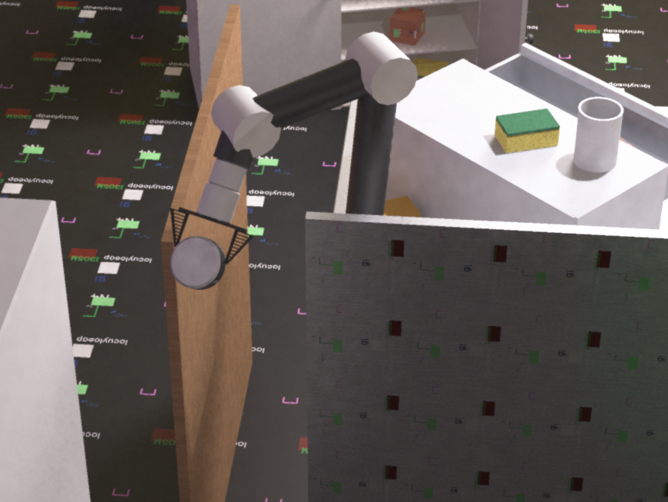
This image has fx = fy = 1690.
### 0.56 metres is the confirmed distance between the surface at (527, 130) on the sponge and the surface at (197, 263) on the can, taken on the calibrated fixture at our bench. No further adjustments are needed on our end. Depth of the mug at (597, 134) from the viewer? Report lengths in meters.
2.51 metres.

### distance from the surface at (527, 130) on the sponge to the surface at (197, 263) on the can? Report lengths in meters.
0.56 metres.

